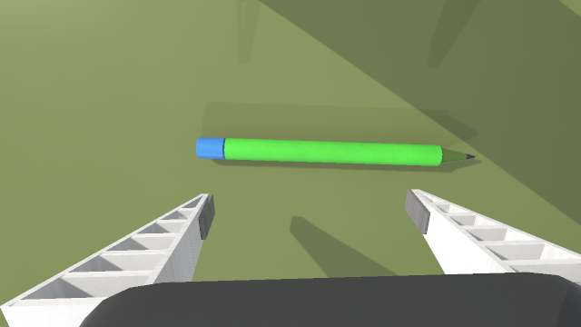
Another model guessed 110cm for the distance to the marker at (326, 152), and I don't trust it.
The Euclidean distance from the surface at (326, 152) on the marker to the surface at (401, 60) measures 6cm.
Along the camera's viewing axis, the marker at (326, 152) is 16cm out.
